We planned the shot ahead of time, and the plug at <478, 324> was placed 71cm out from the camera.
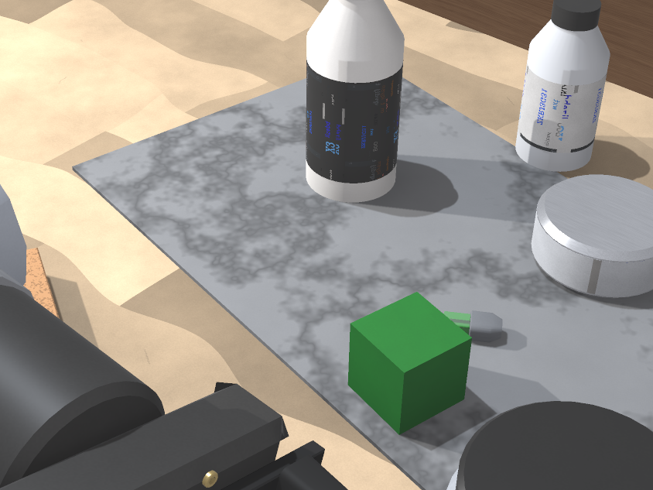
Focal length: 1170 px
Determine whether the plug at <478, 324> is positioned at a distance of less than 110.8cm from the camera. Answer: Yes
